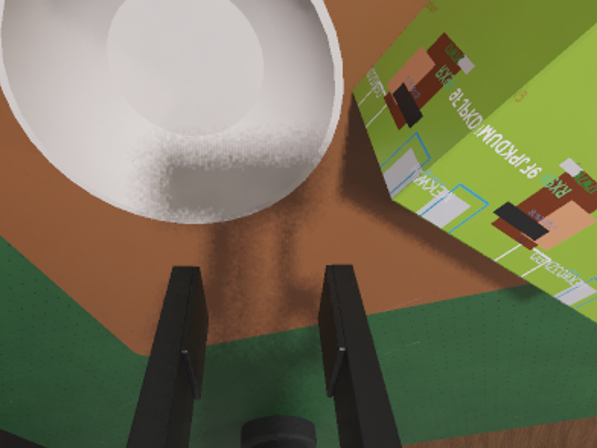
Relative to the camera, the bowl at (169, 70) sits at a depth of 17 cm.
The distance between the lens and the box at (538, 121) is 12 cm.
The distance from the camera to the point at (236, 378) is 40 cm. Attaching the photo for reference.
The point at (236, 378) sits 40 cm from the camera.
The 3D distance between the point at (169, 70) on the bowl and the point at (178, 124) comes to 3 cm.
